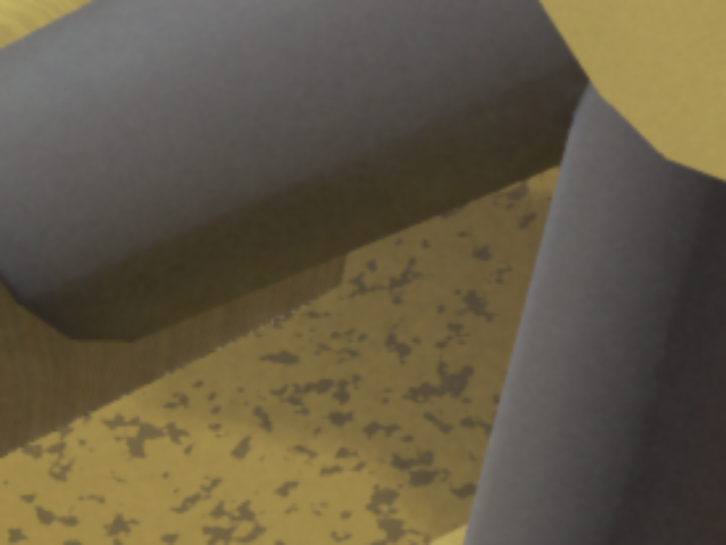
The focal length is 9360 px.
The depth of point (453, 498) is 1469 mm.
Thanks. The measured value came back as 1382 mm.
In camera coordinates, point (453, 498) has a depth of 1382 mm.
